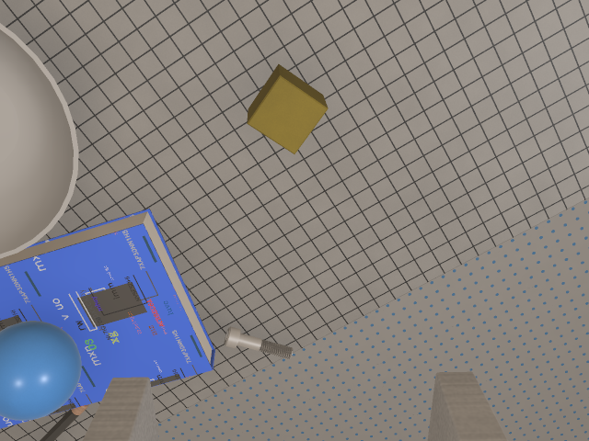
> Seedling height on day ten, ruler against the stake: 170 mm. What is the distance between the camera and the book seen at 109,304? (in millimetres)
426
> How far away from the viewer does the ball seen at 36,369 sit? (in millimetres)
379
